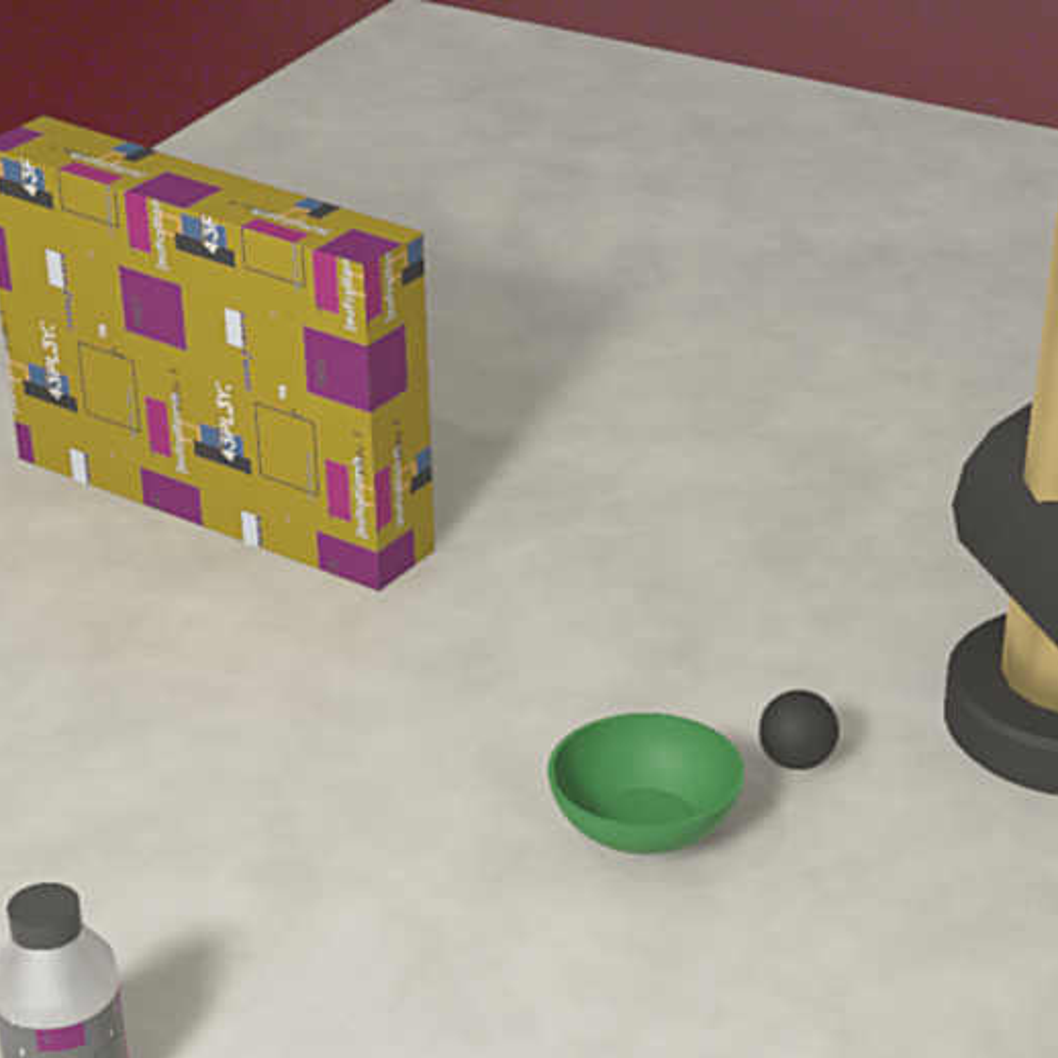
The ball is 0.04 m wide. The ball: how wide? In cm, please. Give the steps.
True size = 4.0 cm (from the question)
Answer: 4.0 cm
